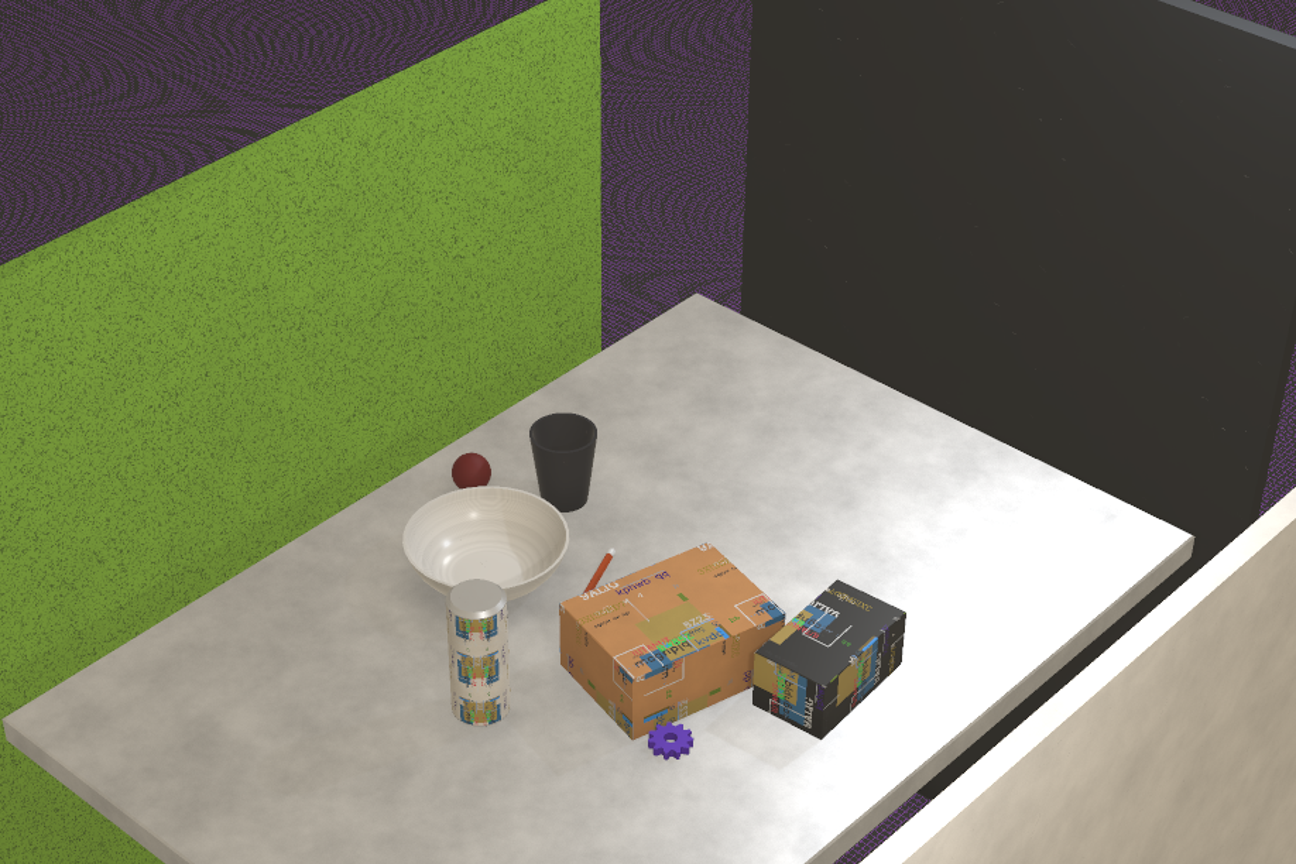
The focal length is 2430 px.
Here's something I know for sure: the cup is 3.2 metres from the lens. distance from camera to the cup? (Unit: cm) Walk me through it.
Depth = 320.0 cm (from the question)
No estimate is needed, so the answer is 320.0 cm.
